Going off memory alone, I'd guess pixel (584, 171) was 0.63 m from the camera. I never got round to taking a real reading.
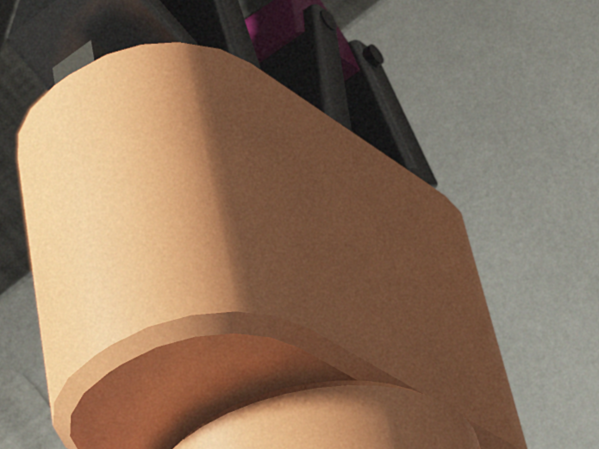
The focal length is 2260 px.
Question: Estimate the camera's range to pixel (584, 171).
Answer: 0.813 m

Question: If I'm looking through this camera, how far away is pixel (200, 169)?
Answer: 0.345 m

